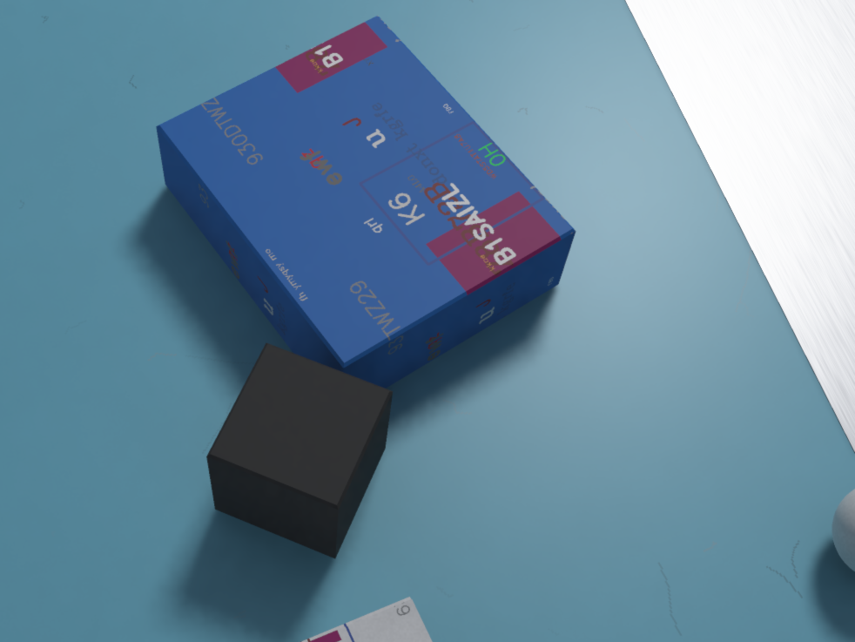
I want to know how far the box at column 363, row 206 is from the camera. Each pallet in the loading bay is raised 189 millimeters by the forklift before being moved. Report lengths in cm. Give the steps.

Physical size ≈ 8.0 cm
Opposite edges: (245, 290), (471, 118)
Size in the image = √((471 - 245)² + (290 - 118)²) = 284 px
Focal length ≈ 1280 px
Distance from the camera = focal length × physical size / size in the image = 1280 × 8.0 / 284 = 36.1 cm
